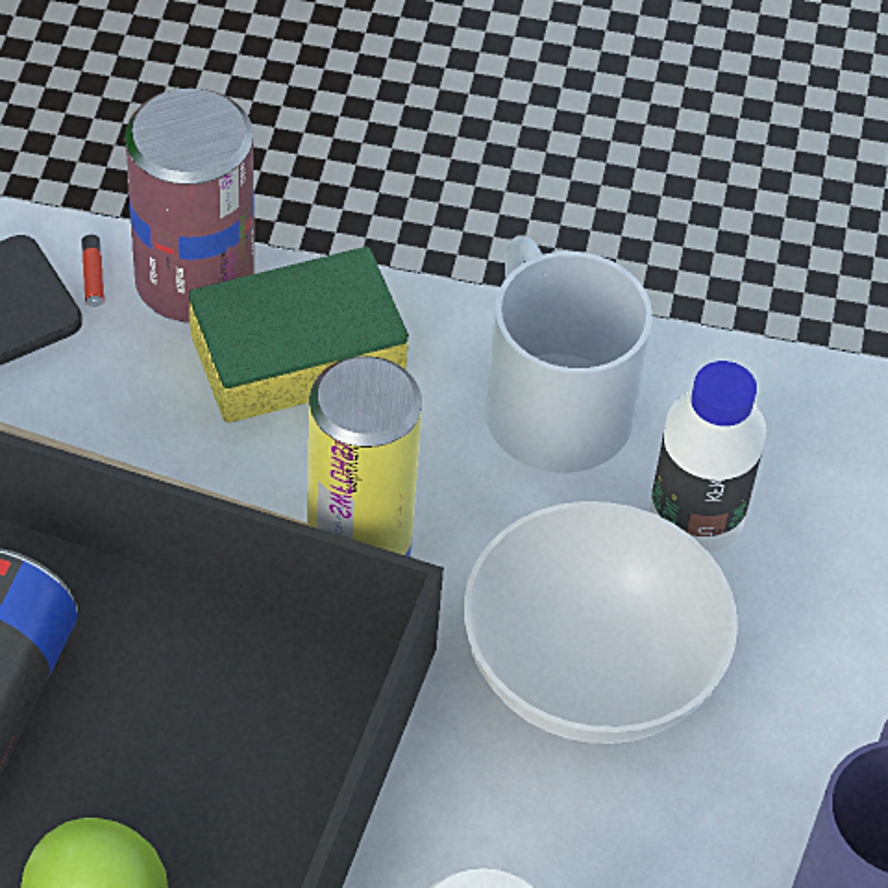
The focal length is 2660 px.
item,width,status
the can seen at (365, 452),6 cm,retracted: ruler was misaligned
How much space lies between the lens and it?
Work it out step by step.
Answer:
Real size ≈ 5.1 cm
Edge pixels: (309, 450), (416, 458)
Size in the image = √((416 - 309)² + (458 - 450)²) = 107 px
Distance = focal length · real size / size in the image = 2660 · 5.1 / 107 = 126.8 cm
